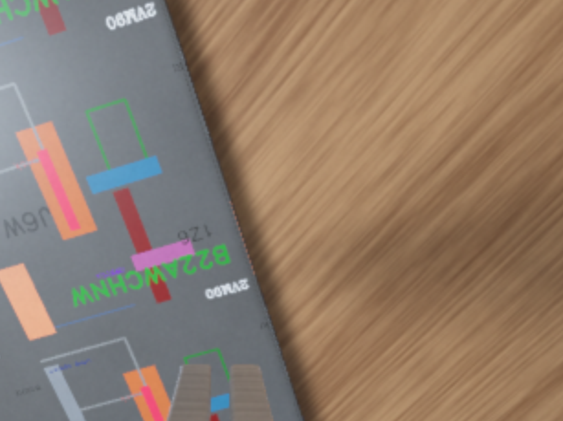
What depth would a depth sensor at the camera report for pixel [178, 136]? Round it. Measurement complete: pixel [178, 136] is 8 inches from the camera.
8 inches
